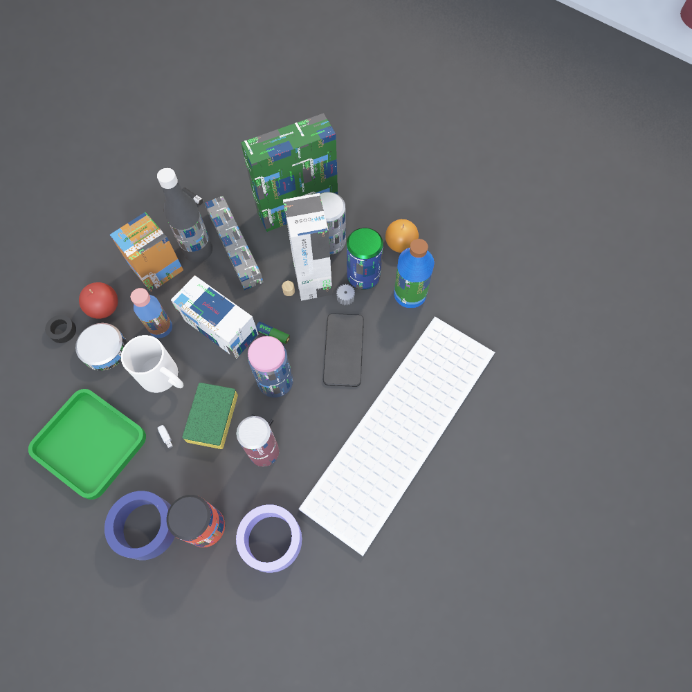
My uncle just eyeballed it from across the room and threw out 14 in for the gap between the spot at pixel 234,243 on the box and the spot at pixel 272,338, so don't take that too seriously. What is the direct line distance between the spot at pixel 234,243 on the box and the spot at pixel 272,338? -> 11.3 in
